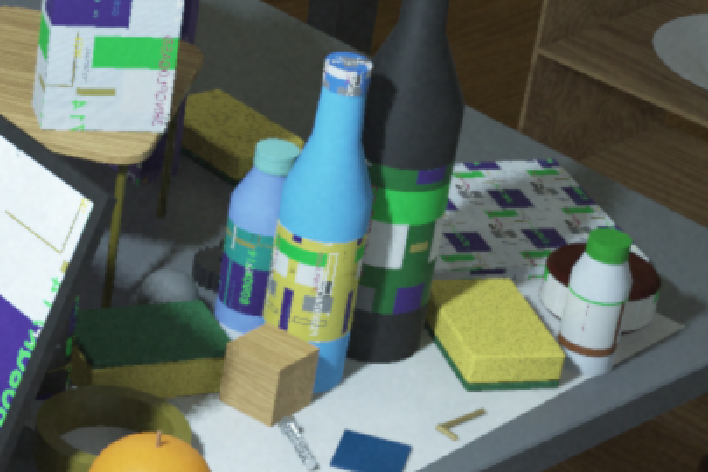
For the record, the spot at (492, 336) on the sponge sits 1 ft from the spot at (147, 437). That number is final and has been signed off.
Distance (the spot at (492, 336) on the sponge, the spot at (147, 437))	1 ft.
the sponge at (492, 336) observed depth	5 ft.
